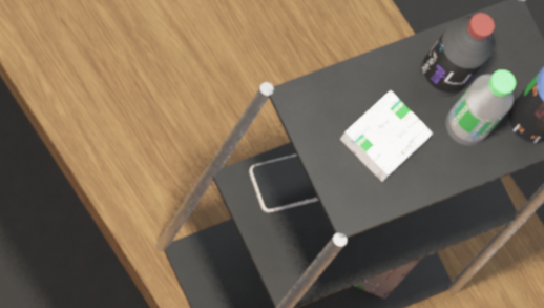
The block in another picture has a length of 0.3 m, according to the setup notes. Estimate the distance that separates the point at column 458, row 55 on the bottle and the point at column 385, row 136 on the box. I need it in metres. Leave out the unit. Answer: 0.14
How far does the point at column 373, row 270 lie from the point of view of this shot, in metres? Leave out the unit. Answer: 4.43
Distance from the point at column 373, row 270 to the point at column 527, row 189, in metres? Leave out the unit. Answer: 1.21
